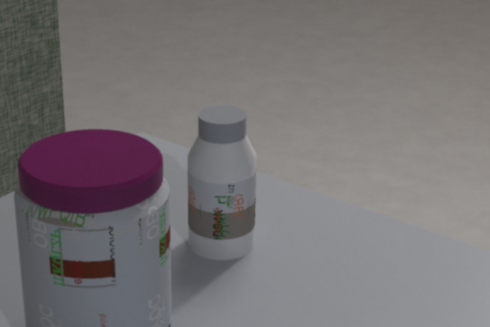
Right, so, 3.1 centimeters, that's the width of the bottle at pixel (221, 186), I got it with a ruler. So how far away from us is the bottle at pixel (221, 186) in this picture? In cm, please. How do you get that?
True size = 3.1 cm (from the question)
Endpoints: (188, 182), (255, 182)
Size in the image = 255 - 188 = 67 px
Focal length ~ 1130 px
Depth = focal length * true size / size in the image = 1130 * 3.1 / 67 = 52.3 cm
